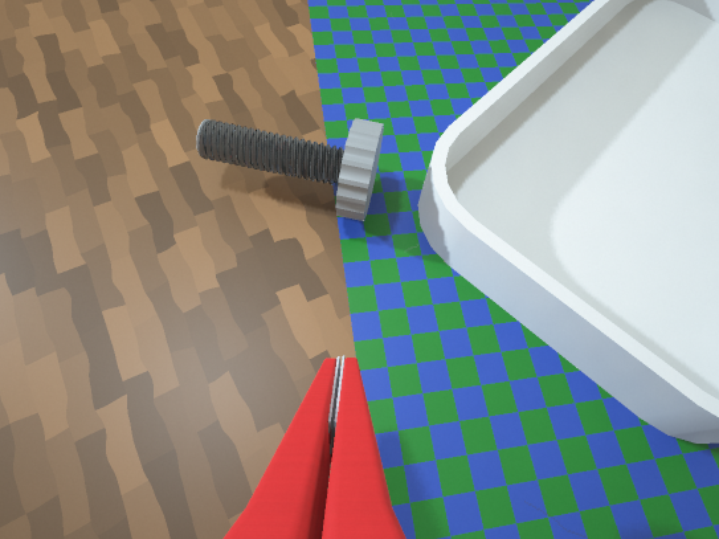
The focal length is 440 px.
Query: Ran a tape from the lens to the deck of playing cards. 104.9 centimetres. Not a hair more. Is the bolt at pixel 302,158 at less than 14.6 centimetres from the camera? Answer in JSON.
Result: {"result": false}
